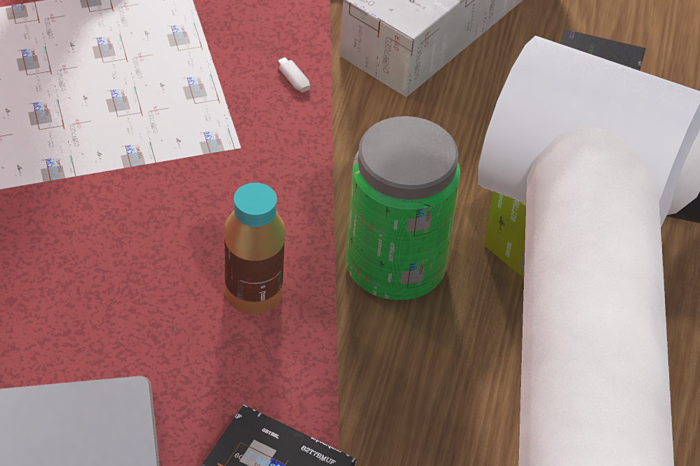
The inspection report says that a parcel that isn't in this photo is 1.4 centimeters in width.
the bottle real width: 4 centimeters
